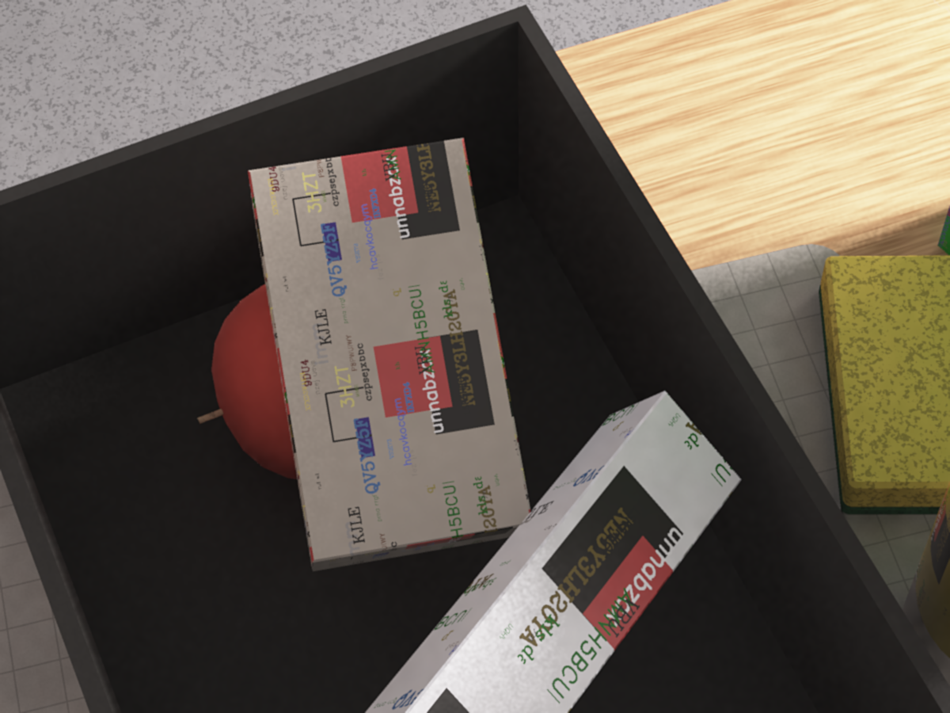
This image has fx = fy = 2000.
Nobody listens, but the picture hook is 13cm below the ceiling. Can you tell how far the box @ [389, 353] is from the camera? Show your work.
Physical size ≈ 14.4 cm
Opposite edges: (357, 154), (423, 551)
Size in the image = √((423 − 357)² + (551 − 154)²) = 402 px
Distance = focal length × physical size / size in the image = 2000 × 14.4 / 402 = 71.6 cm
